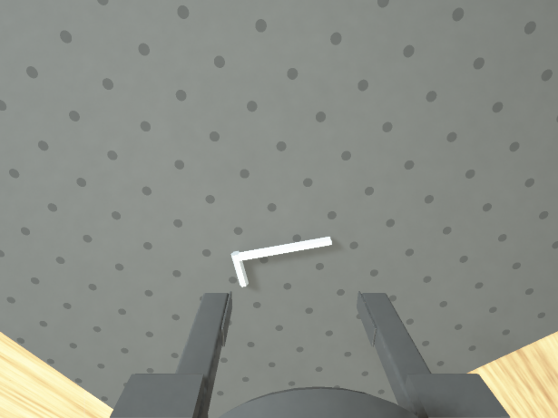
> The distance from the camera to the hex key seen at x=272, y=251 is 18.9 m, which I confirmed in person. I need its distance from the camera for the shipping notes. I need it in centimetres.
I think there's been a mix-up: it looks like 18.9 cm, not 18.9 m.
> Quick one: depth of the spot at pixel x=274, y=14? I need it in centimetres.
14.5 cm.
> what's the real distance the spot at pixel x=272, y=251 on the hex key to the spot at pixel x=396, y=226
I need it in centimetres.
8 cm.
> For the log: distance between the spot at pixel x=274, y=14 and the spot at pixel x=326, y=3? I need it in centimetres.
2.5 cm.
